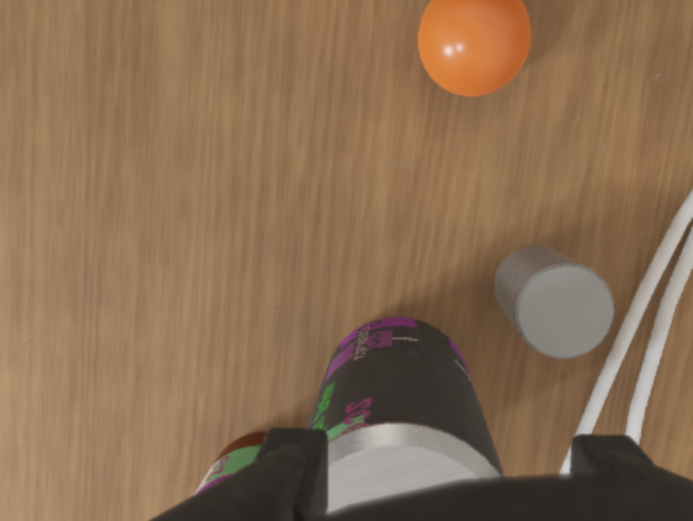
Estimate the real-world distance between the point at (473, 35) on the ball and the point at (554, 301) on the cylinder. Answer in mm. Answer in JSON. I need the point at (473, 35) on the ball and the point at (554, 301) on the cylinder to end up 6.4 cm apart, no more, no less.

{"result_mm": 99}

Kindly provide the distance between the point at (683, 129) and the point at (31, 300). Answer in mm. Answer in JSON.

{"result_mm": 298}

